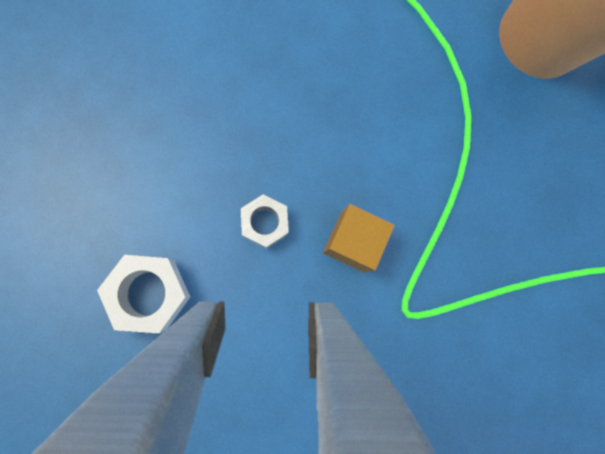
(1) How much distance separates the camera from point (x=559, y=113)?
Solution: 30.3 cm
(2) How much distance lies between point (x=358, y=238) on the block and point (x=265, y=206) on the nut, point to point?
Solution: 5.6 cm
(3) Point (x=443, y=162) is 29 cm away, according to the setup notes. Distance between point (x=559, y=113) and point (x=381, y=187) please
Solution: 13 cm
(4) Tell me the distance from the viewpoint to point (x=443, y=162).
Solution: 29 cm
